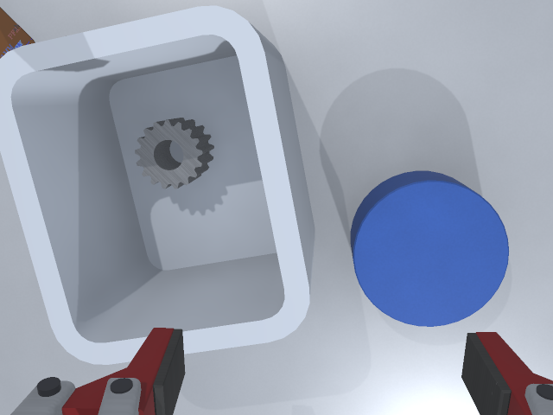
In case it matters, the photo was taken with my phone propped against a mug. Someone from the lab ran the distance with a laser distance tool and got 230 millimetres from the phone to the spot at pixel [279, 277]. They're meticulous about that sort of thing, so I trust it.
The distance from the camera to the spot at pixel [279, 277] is 230 millimetres.
